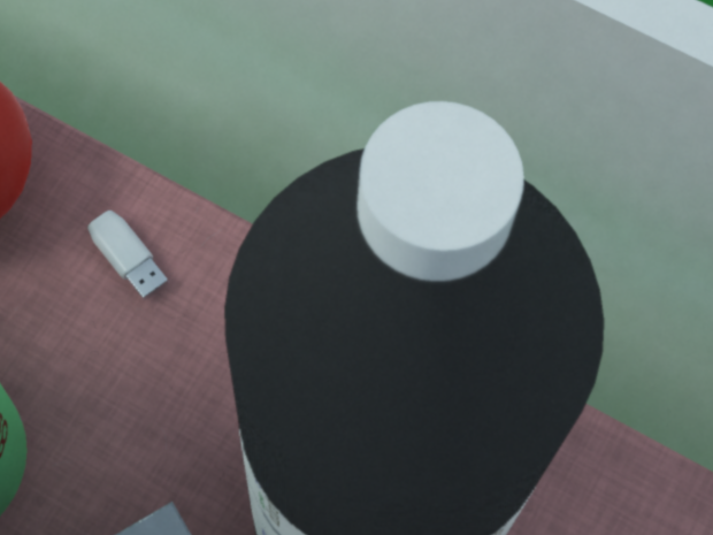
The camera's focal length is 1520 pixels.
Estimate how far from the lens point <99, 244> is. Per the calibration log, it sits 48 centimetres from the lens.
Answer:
48 centimetres.
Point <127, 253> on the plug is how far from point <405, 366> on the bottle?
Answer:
I get 24 centimetres.
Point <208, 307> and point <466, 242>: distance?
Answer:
27 centimetres
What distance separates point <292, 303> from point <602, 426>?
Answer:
Straight line: 23 centimetres.
